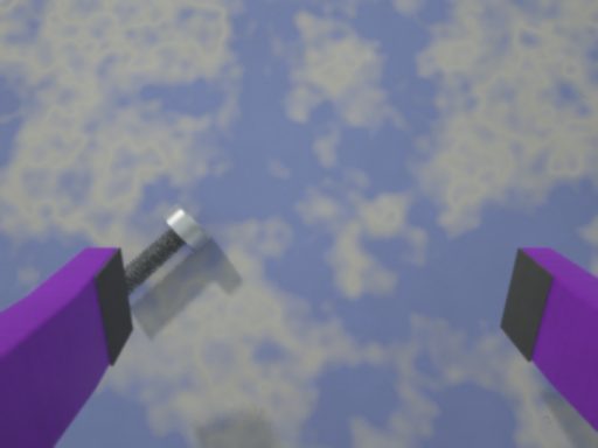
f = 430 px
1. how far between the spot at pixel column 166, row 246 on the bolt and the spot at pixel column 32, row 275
5 centimetres
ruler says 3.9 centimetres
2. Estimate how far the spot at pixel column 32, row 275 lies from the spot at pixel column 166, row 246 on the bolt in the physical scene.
3.9 centimetres
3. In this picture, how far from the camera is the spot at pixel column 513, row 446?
9.8 centimetres
